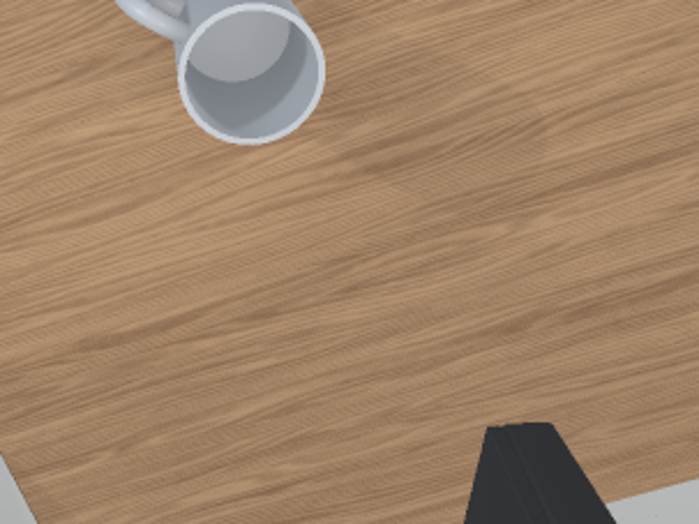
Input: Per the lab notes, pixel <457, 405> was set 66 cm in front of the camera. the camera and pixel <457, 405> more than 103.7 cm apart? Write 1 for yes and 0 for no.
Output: 0
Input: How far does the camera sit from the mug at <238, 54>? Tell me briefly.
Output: 50.7 cm from the camera.
